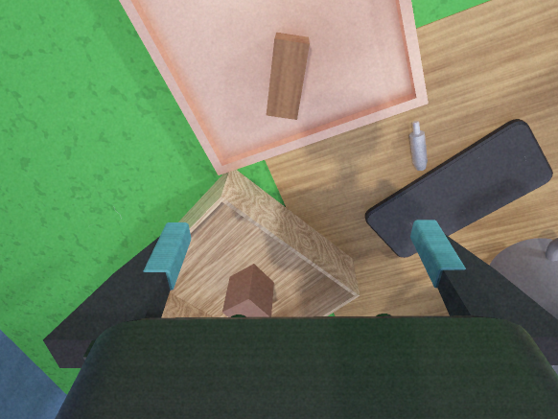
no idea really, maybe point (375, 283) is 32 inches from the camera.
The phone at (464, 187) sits 12.5 inches from the camera.
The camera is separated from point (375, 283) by 15.9 inches.
